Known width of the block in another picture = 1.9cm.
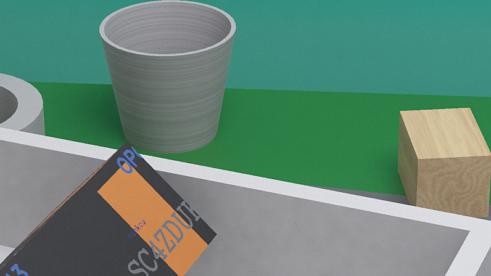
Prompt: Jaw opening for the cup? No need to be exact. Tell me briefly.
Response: Edge to edge, the cup spans 8cm.

